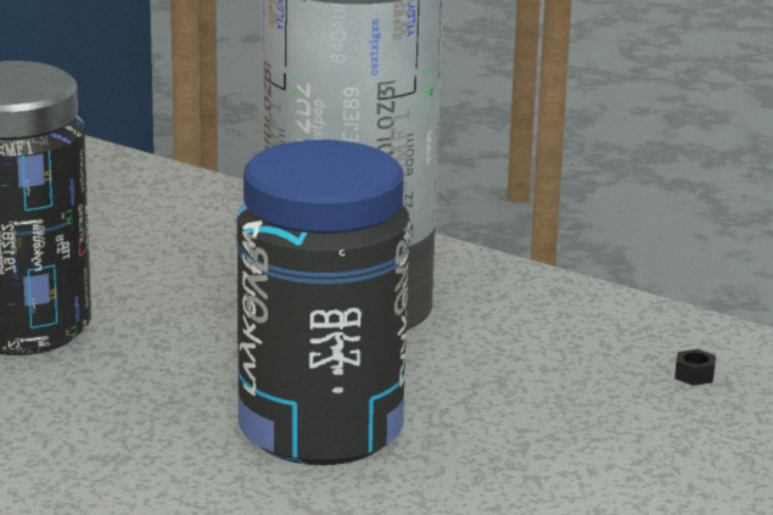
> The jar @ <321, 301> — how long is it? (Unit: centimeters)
Around 12.5 centimetres long.
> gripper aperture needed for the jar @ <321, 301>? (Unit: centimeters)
Approximately 6.4 centimetres.
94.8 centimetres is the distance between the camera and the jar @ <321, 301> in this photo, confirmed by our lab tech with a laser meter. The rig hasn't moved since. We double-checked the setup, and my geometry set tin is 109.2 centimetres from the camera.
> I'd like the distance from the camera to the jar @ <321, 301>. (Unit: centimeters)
94.8 centimetres from the camera.
